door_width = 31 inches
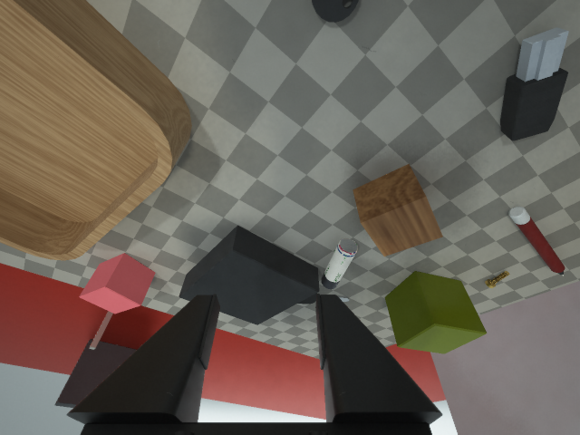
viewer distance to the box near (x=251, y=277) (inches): 7.8
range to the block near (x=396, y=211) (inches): 5.6
